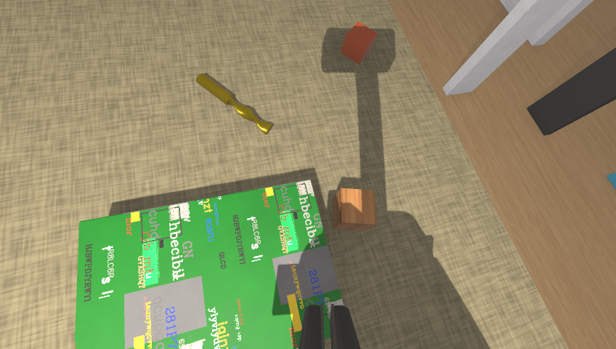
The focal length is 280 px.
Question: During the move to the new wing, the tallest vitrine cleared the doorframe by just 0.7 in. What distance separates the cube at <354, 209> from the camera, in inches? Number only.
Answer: 9.3

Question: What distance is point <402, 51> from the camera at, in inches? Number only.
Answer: 14.3

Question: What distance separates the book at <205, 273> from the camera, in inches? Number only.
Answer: 7.8

